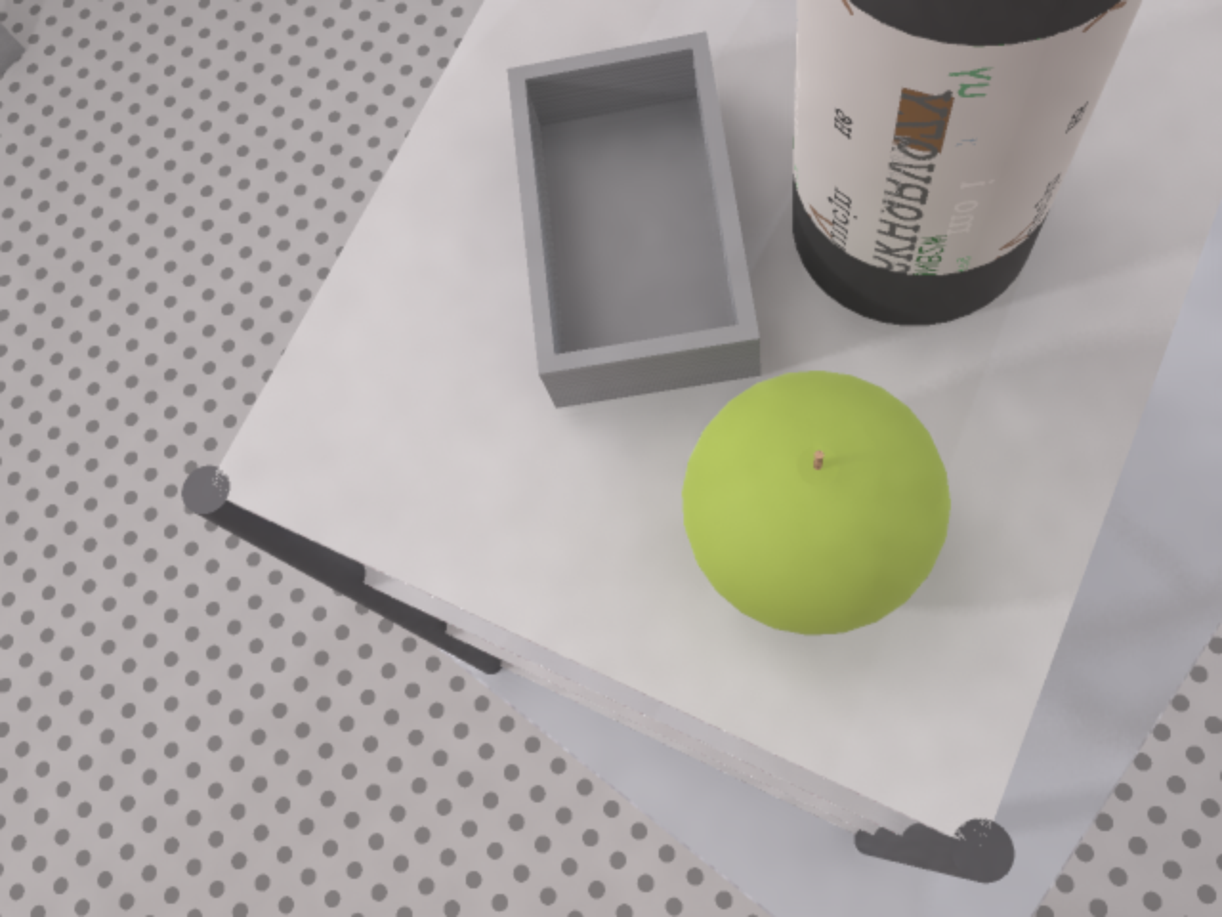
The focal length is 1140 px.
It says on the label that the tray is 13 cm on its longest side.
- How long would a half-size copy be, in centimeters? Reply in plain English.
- That would be 6.5 cm.
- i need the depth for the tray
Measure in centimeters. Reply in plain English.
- It's 43.7 cm away.
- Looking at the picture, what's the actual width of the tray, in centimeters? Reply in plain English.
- 7.5 cm
